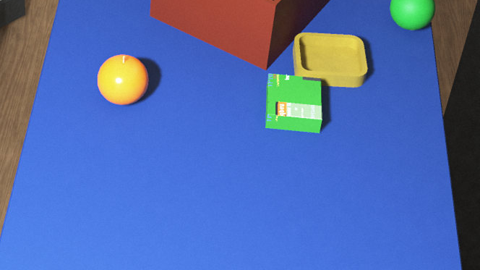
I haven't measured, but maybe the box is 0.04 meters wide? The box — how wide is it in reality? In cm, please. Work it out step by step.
Distance ≈ 160.1 cm
Opposite edges: (266, 100), (321, 105)
Size in pixels = sqrt((321 - 266)^2 + (105 - 100)^2) = 55 px
Focal length ≈ 1180 px
True size = distance * size in pixels / focal length = 160.1 * 55 / 1180 = 7.5 cm
